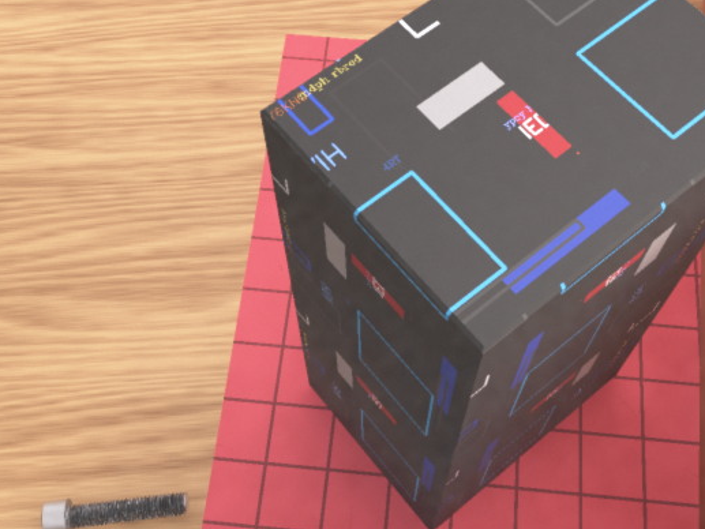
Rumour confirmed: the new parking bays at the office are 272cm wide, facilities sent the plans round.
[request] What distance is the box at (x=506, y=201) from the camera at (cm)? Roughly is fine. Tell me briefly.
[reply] Measured from the camera, the box at (x=506, y=201) is 19cm away.
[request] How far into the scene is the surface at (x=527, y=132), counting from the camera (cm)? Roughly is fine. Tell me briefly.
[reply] The camera sees the surface at (x=527, y=132) at a depth of 19cm.
